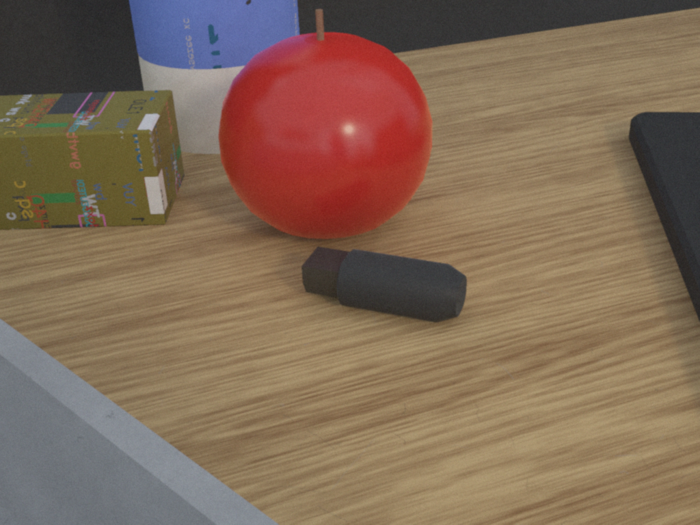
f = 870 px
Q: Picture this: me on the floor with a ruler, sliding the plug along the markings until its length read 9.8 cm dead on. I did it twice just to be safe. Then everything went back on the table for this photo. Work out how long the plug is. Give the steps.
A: Actual span ≈ 9.8 cm (your figure)
So the length is 9.8 cm.
